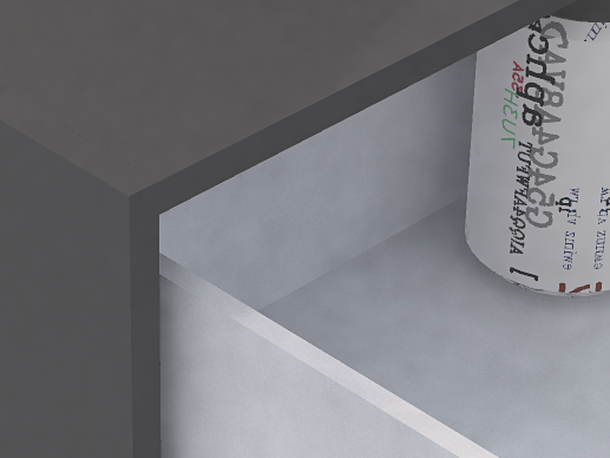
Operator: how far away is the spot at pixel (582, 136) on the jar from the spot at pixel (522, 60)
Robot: Around 3.6 cm.
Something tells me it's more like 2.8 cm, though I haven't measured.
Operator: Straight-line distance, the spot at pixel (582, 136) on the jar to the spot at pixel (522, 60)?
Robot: ~3.6 cm
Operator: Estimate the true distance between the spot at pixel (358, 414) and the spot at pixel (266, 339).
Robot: Roughly 3.9 cm.
